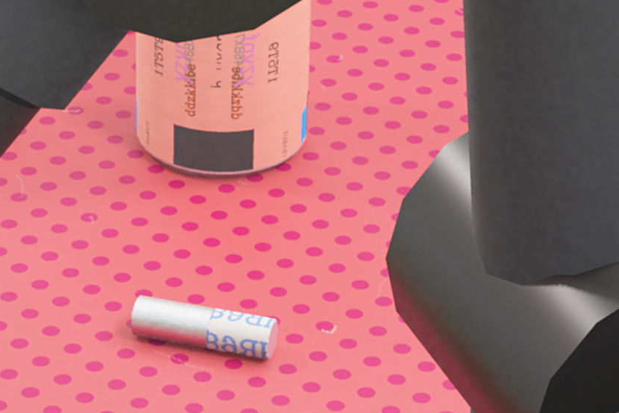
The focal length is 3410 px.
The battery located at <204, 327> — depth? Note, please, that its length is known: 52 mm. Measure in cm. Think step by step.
Real span ≈ 5.2 cm (from the question)
Endpoints: (131, 314), (276, 340)
Span in pixels = √((276 − 131)² + (340 − 314)²) = 147 px
Depth = focal length × real span / span in pixels = 3410 × 5.2 / 147 = 120.6 cm
